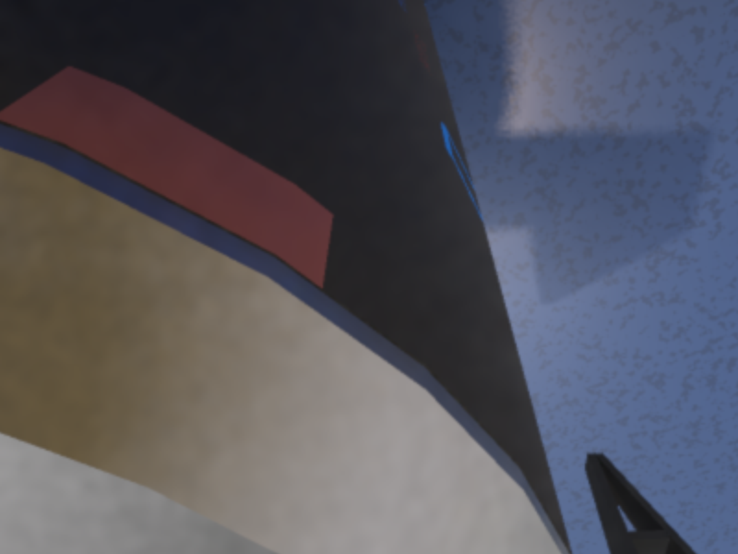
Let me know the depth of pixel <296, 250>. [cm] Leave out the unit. 1.8
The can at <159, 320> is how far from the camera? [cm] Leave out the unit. 1.6
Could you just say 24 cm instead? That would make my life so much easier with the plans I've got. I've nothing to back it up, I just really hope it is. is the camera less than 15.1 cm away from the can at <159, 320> Yep.
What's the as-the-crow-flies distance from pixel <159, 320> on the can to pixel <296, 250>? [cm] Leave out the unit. 0.4
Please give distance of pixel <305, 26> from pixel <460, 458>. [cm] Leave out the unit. 2.6
